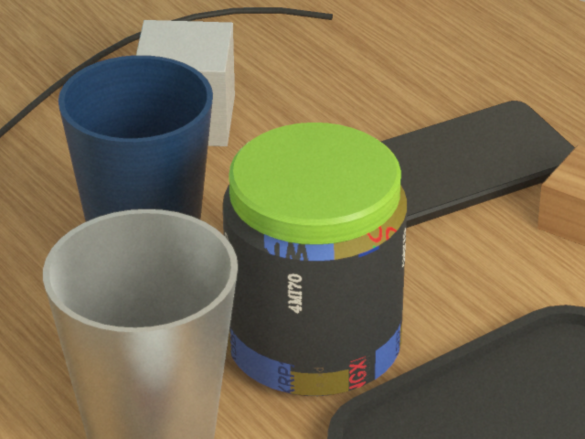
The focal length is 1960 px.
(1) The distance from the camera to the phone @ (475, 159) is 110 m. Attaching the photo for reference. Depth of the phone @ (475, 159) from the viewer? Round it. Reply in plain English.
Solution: 110 m can't be right. It looks like about 111 cm.
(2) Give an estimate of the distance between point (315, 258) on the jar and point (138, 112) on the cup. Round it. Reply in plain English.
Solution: Straight line: 17 cm.
